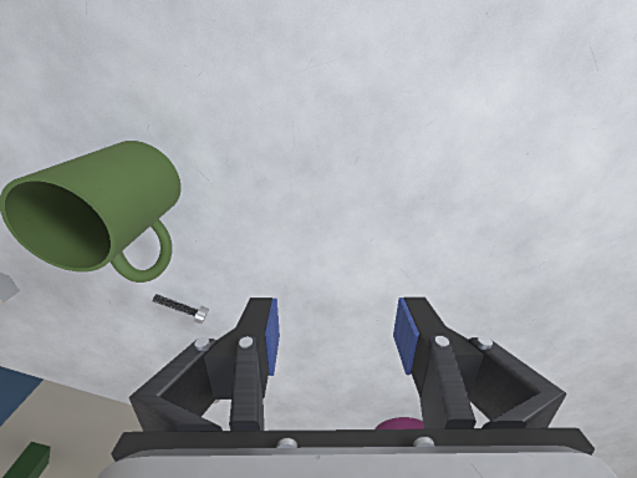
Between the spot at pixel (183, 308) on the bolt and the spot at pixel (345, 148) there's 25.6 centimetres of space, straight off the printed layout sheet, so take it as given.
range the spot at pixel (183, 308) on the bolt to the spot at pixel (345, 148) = 25.6 centimetres.
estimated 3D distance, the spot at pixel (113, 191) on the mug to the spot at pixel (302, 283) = 19.8 centimetres.
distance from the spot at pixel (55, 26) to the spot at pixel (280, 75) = 16.9 centimetres.
